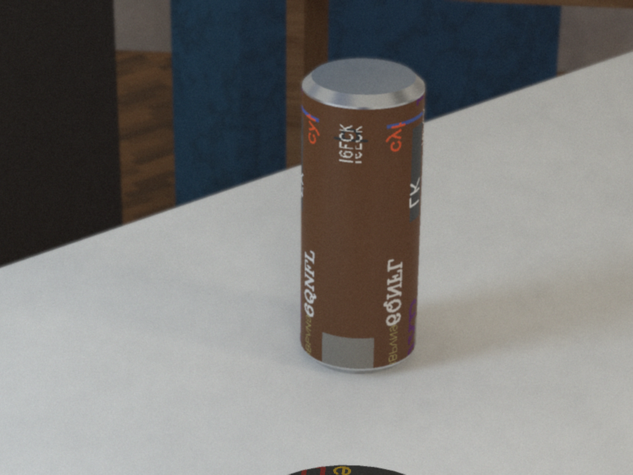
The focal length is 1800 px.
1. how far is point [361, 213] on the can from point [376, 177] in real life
roughly 0.018 metres
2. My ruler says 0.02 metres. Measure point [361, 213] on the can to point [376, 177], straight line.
0.02 metres
